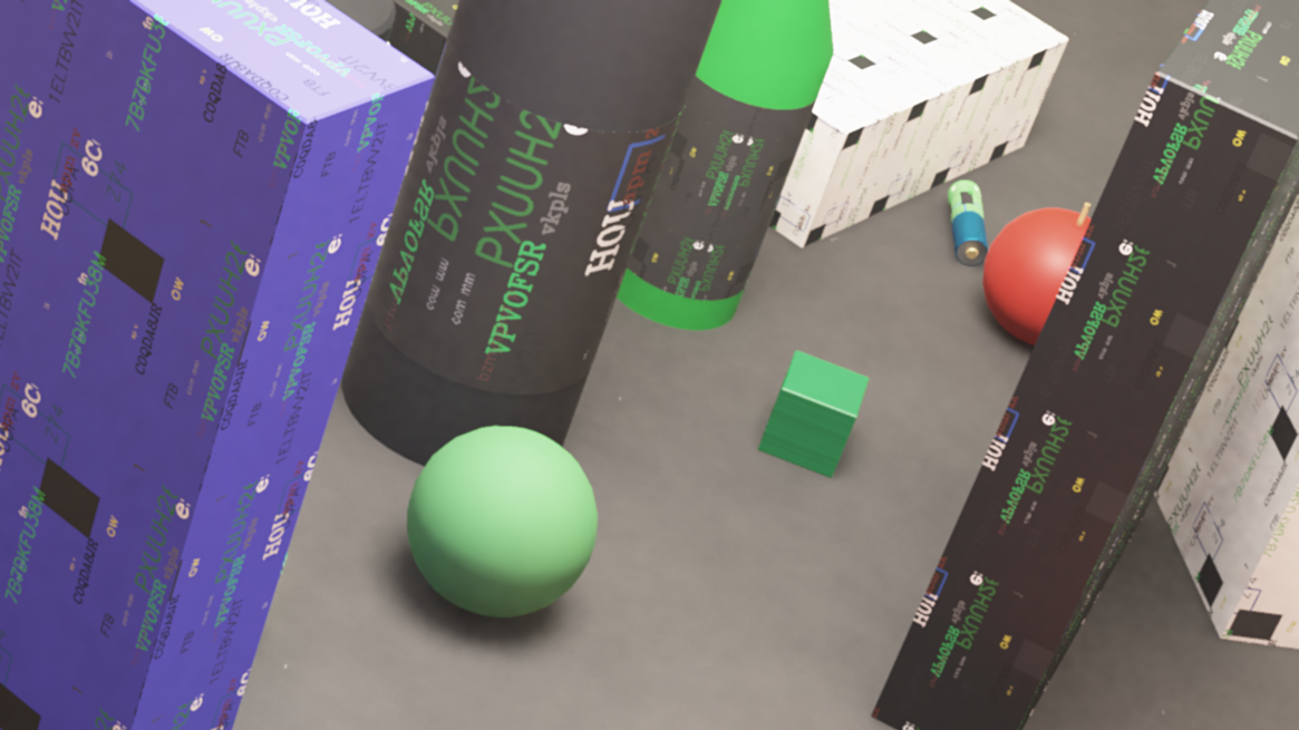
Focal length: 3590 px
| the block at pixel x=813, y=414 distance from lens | 138.2 cm. |
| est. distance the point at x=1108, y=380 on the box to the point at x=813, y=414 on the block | 21.7 cm. |
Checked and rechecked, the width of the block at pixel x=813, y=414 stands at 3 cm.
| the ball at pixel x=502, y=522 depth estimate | 120.2 cm. |
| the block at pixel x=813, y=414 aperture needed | 3 cm. |
